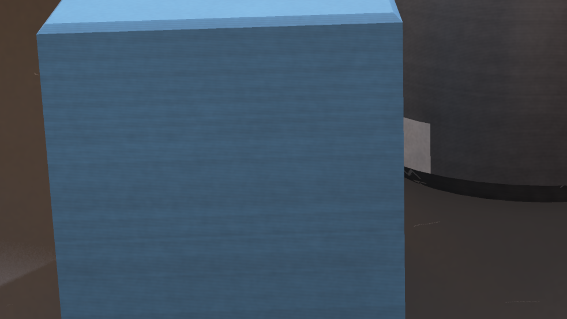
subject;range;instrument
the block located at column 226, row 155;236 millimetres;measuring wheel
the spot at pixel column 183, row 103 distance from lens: 233 millimetres.
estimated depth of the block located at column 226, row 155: 236 millimetres.
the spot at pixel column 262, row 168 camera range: 237 millimetres.
